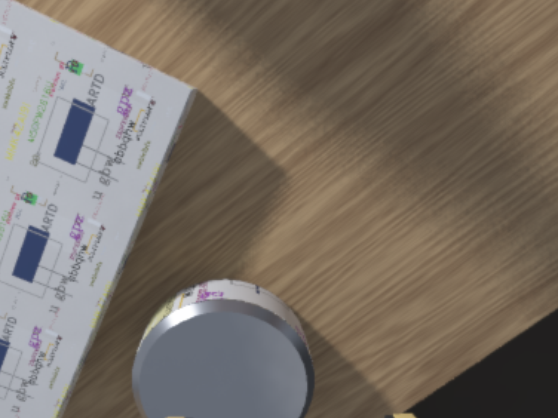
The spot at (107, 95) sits 21 centimetres from the camera.
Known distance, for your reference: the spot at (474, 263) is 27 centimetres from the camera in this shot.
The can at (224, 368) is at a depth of 23 centimetres.
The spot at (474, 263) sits 27 centimetres from the camera.
